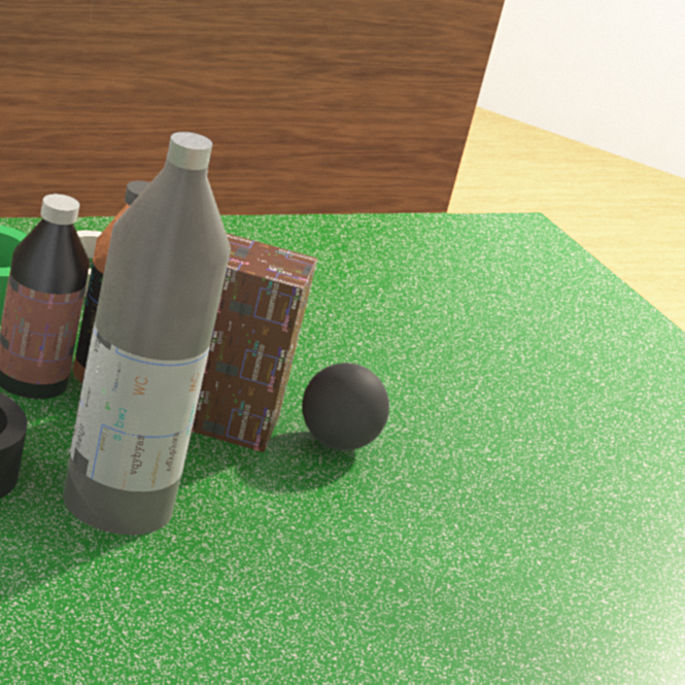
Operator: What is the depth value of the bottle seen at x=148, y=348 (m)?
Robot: 1.39 m
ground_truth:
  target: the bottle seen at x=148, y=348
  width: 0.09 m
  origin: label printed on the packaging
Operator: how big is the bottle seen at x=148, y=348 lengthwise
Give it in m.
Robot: 0.33 m
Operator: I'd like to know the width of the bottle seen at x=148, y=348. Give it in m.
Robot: 0.09 m
